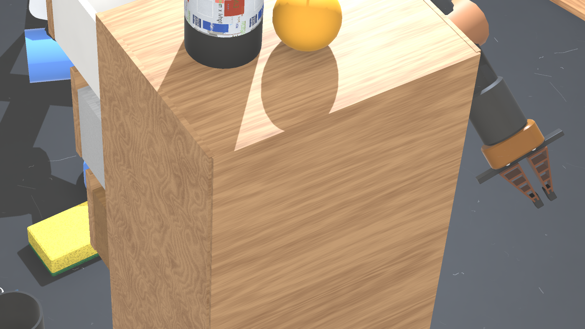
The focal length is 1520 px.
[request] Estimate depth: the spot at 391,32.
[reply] 151cm
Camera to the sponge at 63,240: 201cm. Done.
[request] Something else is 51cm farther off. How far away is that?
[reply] 252cm
